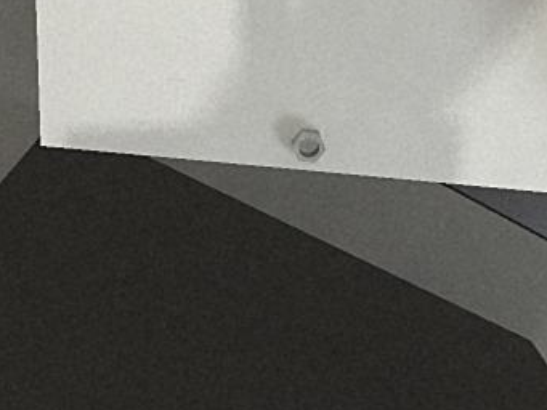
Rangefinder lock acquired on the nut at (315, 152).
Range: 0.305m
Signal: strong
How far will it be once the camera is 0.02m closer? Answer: 0.285m
